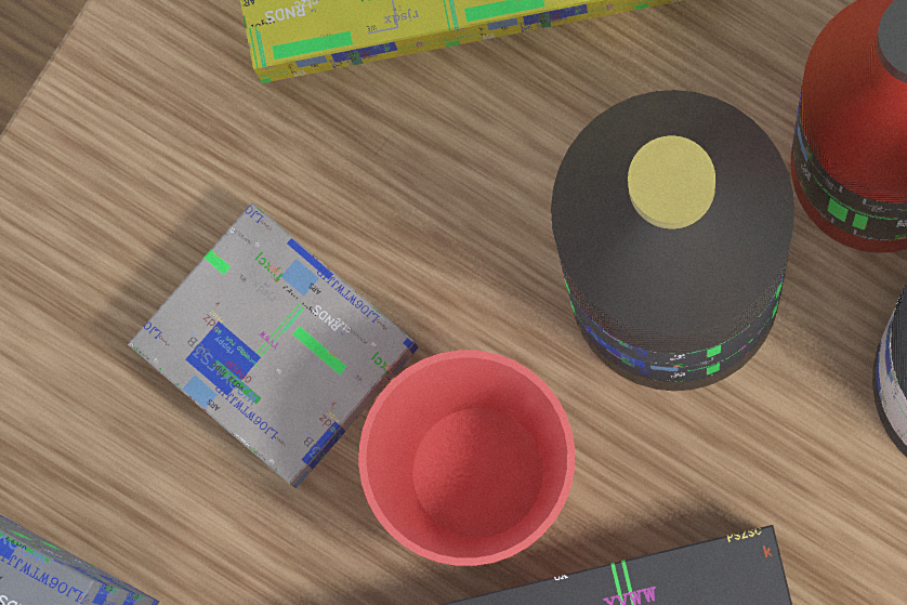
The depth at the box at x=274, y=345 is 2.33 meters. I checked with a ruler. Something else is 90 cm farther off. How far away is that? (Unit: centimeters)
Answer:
323 cm
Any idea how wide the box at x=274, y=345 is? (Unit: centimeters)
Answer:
13 cm
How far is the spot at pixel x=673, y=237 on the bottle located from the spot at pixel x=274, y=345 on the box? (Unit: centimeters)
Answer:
43 cm
